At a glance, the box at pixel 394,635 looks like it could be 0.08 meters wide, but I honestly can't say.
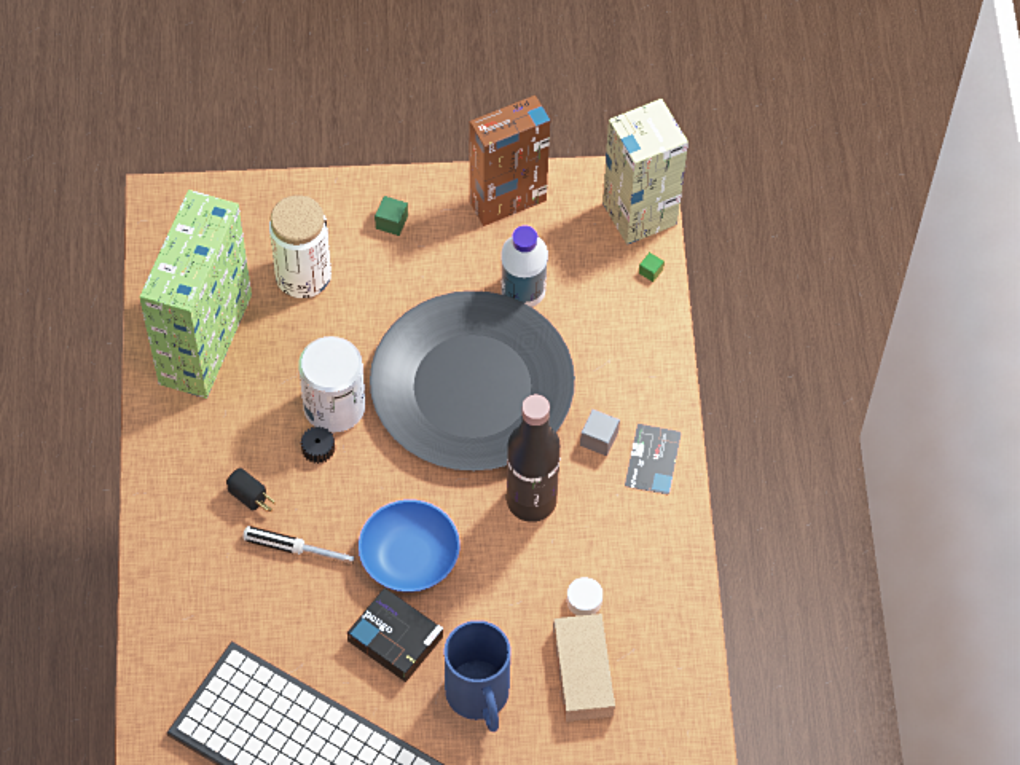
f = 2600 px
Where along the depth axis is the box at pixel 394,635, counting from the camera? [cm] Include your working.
Physical span ≈ 8.9 cm
Opposite edges: (363, 612), (425, 656)
Apparent span = √((425 − 363)² + (656 − 612)²) = 76 px
Depth = focal length × physical span / apparent span = 2600 × 8.9 / 76 = 304.5 cm
